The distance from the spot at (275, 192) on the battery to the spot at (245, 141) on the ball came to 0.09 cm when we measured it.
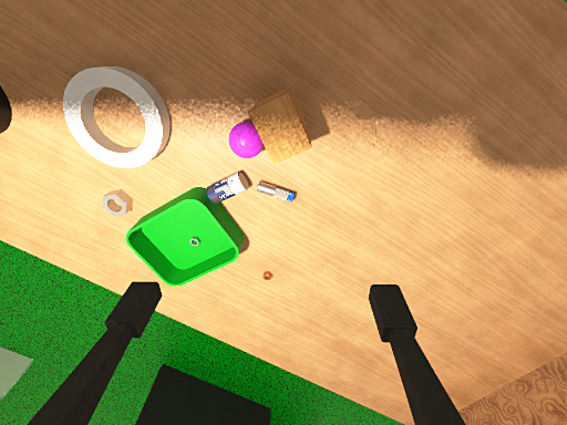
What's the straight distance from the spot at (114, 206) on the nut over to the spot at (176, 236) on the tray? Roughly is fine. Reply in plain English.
About 0.09 m.
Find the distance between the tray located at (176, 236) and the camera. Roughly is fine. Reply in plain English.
Close to 0.45 m.
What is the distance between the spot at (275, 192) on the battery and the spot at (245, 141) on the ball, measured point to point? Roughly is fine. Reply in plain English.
It looks closer to 0.09 m, so I'd double-check that 0.09 cm.
